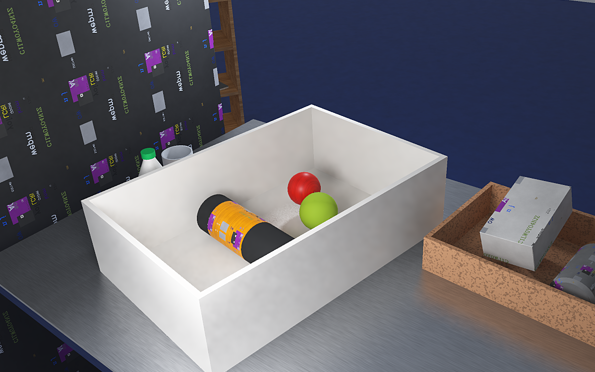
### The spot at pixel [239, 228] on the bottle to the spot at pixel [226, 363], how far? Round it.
30 cm

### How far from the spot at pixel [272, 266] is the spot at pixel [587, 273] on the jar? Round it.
53 cm

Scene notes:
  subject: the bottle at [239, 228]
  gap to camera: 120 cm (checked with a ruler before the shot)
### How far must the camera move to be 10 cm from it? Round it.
110 cm

